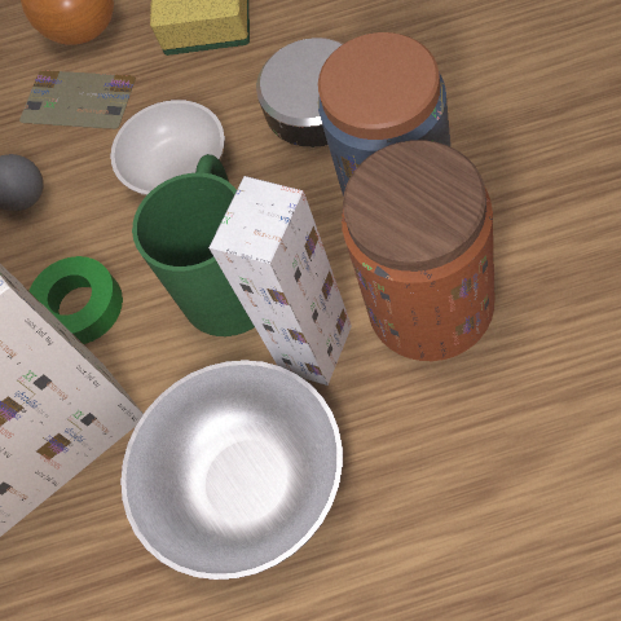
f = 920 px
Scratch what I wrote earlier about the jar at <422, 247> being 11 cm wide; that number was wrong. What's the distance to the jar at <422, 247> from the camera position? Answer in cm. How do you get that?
Actual span ≈ 8.2 cm
Opposite edges: (349, 252), (491, 248)
Span in the image = √((491 - 349)² + (252 - 248)²) = 142 px
Depth = focal length × actual span / span in the image = 920 × 8.2 / 142 = 53.1 cm
